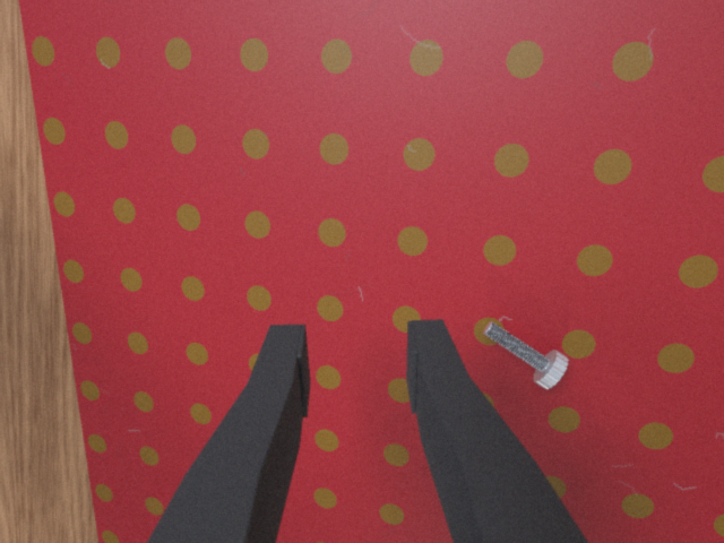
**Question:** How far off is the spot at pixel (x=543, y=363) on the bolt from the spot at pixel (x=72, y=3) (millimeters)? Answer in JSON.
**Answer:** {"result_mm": 236}

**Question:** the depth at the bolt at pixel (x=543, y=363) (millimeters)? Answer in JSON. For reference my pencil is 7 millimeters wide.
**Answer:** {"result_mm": 186}

